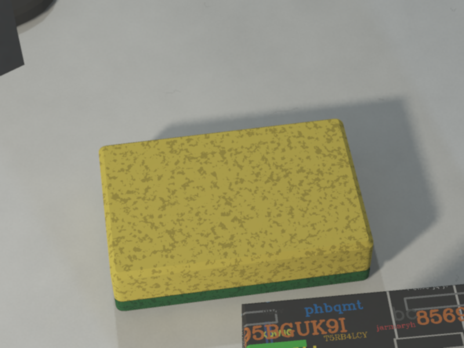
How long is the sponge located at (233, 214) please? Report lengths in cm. 9.5 cm or so.
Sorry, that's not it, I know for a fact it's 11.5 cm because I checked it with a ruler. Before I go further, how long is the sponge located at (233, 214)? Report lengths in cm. Based on your figure, 11.5 cm.
